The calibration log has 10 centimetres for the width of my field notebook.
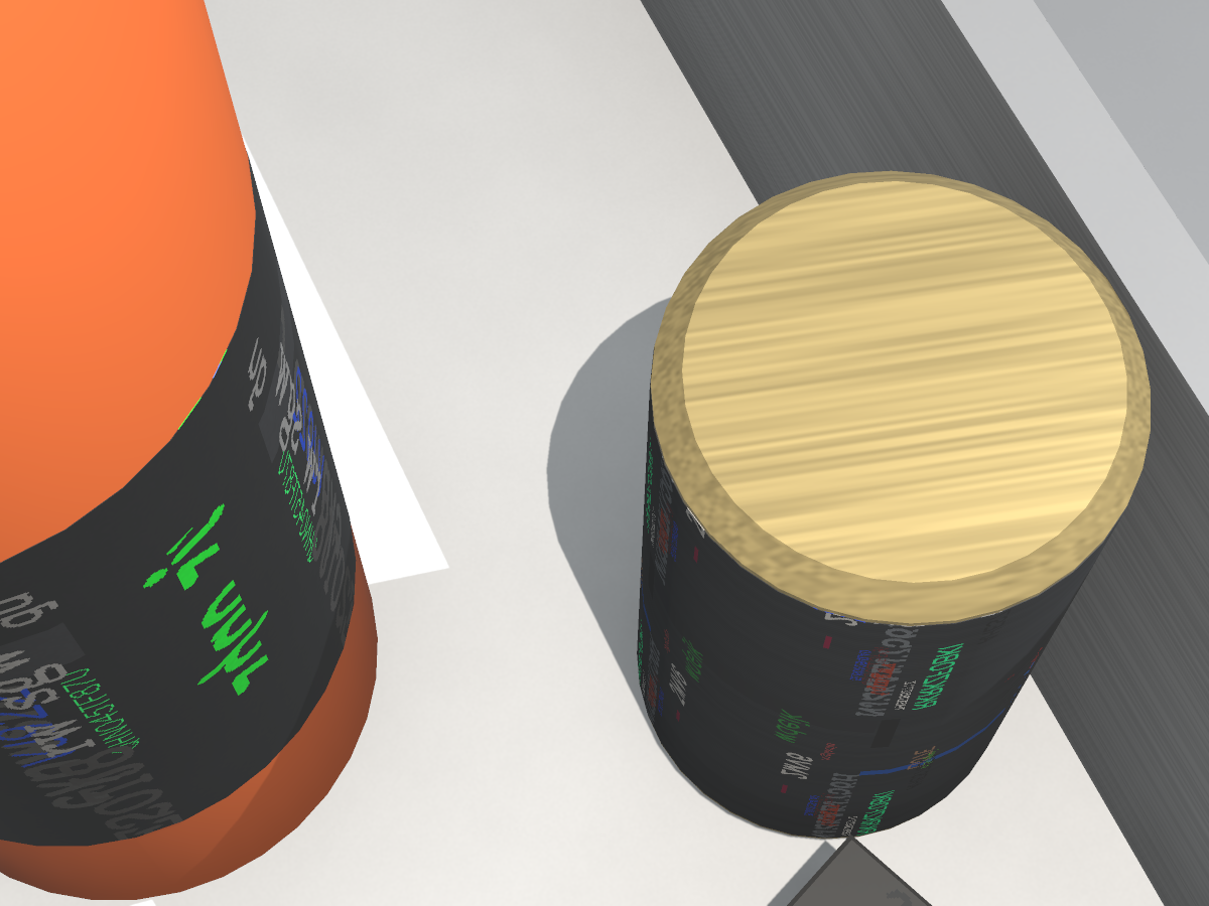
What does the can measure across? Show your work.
Depth ≈ 29.6 cm
Edges: (651, 378), (1062, 617)
Span in the image = √((1062 − 651)² + (617 − 378)²) = 475 px
Focal length ≈ 2200 px
True span = depth × span in the image ÷ focal length = 29.6 × 475 ÷ 2200 = 6.4 cm
